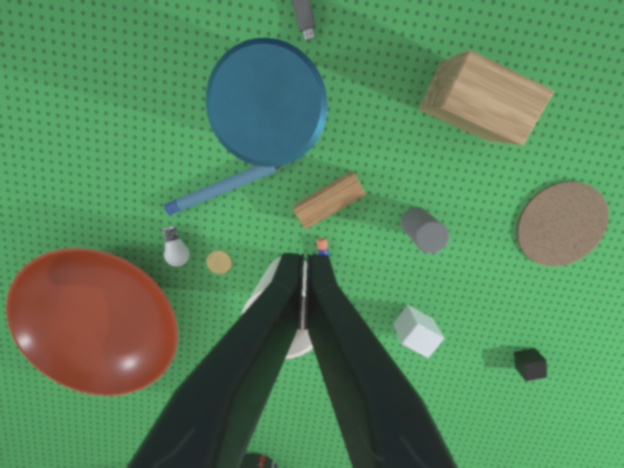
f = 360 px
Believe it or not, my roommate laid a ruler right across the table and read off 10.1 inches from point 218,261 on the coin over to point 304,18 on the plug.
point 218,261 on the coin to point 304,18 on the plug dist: 10.1 inches.
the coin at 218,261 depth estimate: 15.6 inches.
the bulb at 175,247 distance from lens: 14.6 inches.
